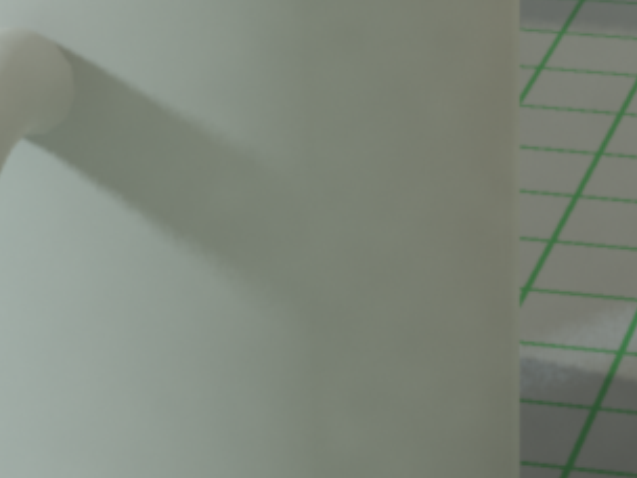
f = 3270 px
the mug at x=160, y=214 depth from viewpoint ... 11.8 inches
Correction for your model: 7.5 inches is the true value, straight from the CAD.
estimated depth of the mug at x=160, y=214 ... 7.5 inches
